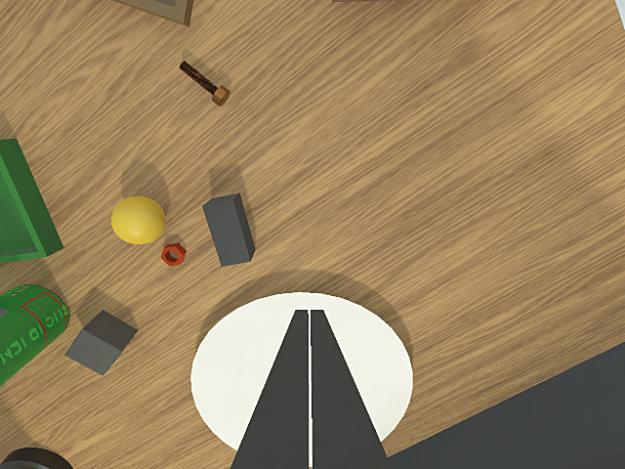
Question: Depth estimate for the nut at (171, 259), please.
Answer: about 0.318 m

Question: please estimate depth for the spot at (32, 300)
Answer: about 0.31 m

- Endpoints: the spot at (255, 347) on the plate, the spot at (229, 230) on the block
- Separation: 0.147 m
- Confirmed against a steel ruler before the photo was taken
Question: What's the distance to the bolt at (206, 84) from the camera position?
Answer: about 0.262 m

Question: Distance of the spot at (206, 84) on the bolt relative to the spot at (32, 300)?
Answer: about 0.265 m

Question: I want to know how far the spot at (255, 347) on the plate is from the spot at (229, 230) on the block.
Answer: 0.147 m

